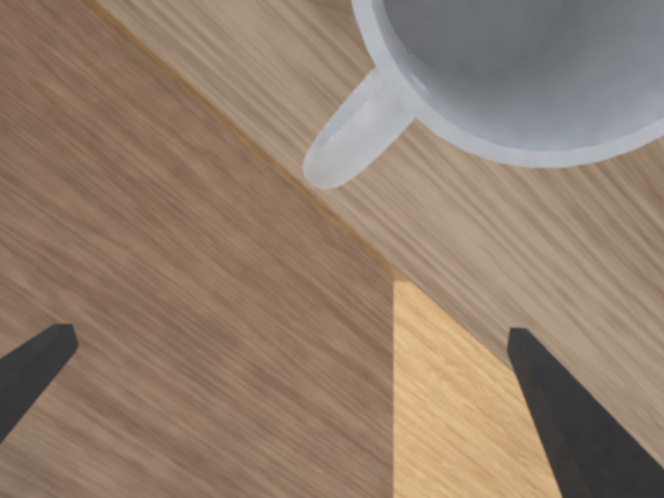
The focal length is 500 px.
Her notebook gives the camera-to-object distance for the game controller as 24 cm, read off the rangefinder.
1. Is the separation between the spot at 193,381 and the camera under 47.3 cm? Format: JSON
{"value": false}
